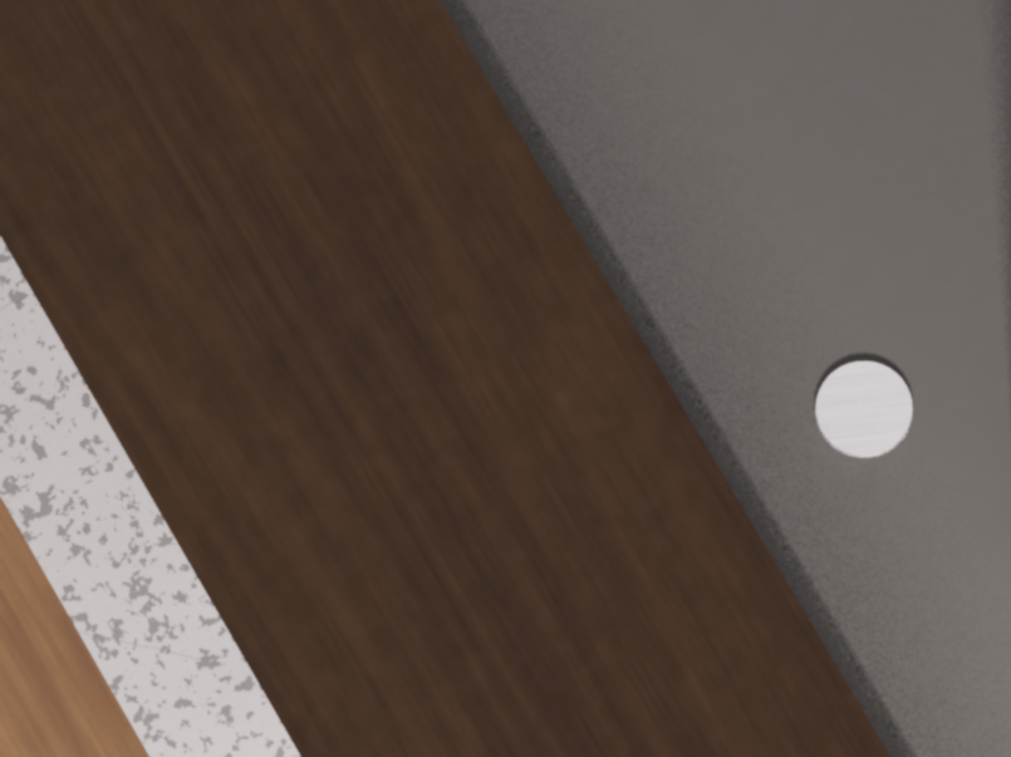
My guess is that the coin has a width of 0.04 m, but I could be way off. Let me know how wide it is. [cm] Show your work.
Depth ≈ 133.2 cm
Opposite edges: (815, 409), (912, 409)
Span in the image = 912 - 815 = 97 px
Focal length ≈ 6930 px
True span = depth * span in the image / focal length = 133.2 * 97 / 6930 = 1.9 cm
